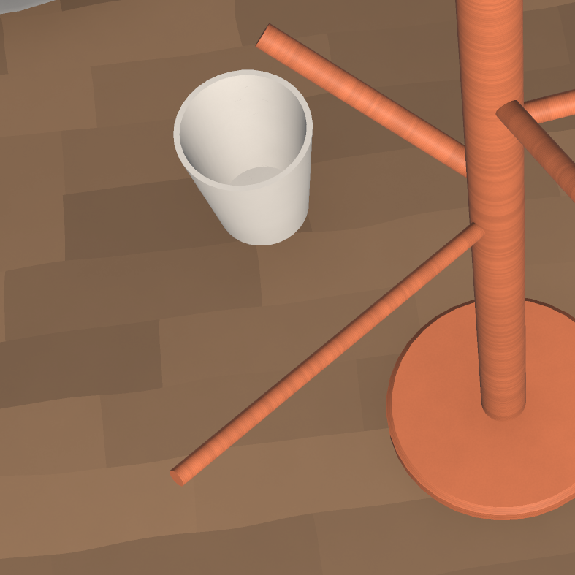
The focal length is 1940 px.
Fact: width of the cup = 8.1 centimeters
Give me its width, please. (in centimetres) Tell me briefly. 8.1 cm wide.
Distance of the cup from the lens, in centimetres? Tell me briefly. Depth: 126.9 cm.
